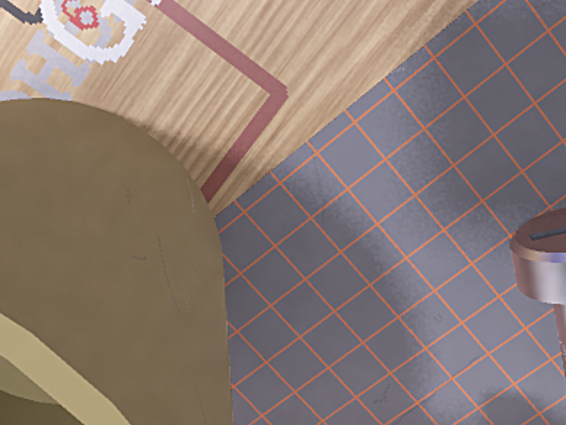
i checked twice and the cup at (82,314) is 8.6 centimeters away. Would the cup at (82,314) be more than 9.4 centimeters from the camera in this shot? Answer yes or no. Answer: No
